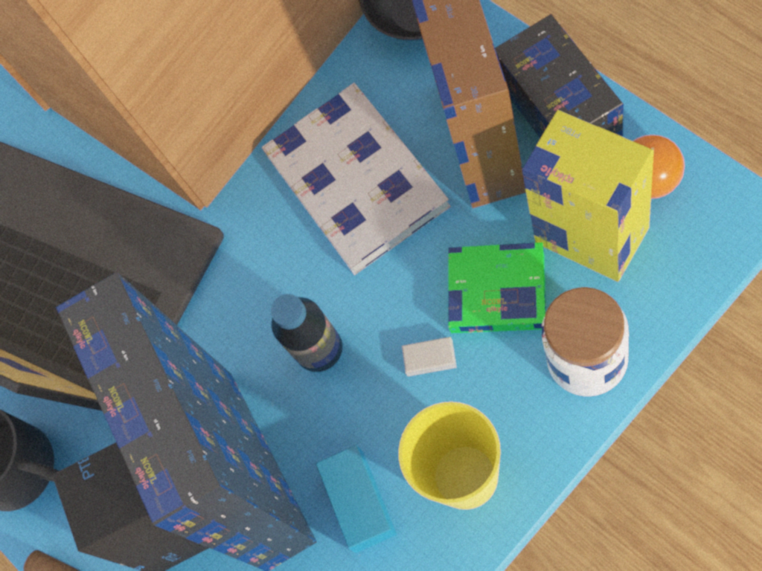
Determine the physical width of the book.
123 mm
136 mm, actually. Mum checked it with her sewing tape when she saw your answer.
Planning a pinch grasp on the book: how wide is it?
136 mm
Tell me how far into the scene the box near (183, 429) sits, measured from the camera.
928 mm
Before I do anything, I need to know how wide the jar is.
82 mm
